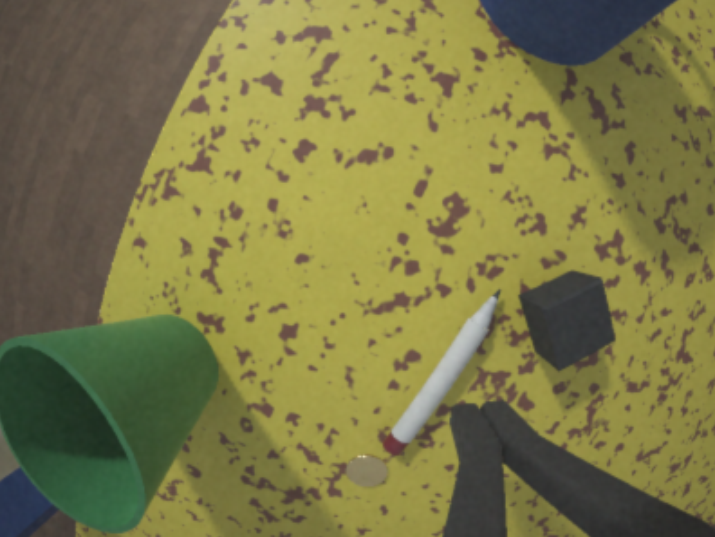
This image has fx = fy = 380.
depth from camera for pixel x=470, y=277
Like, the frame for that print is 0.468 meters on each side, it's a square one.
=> 0.176 meters.
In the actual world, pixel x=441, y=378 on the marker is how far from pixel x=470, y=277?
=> 0.05 meters.
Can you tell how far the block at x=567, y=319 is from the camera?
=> 0.144 meters.
